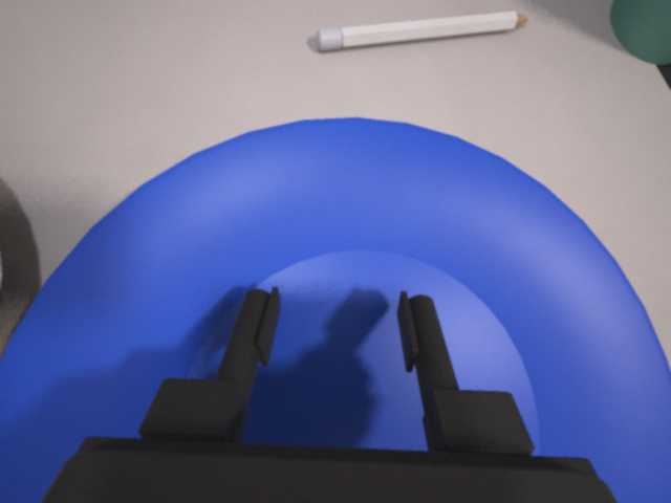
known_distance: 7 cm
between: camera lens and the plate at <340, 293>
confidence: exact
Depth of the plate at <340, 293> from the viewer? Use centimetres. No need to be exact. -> 7
